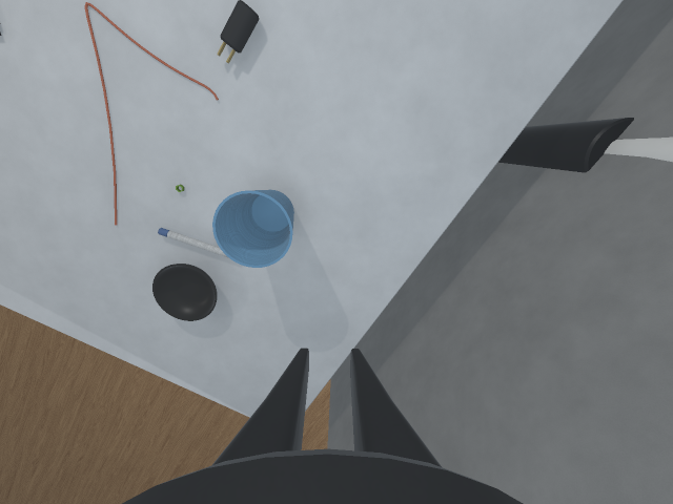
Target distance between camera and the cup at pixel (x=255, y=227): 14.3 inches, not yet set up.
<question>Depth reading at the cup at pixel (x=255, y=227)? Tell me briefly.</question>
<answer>16.9 inches, roughly.</answer>
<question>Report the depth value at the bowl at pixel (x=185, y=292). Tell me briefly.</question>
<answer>The bowl at pixel (x=185, y=292) sits about 18.8 inches away.</answer>
